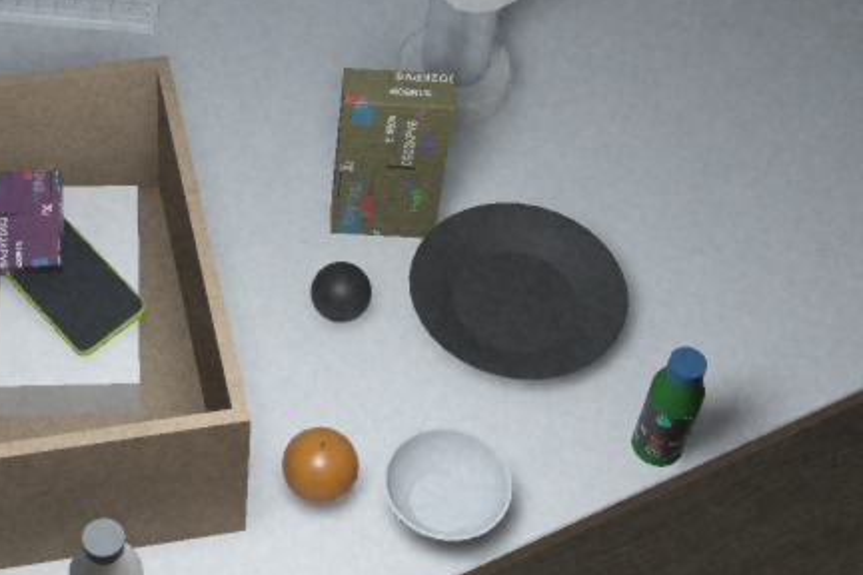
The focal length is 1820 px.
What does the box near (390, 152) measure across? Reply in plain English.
Probably around 0.1 meters.
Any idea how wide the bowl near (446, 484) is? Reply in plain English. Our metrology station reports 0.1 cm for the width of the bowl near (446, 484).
It looks closer to 0.1 meters, so I'd double-check that 0.1 cm.
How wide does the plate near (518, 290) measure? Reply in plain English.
The plate near (518, 290): about 0.19 meters.
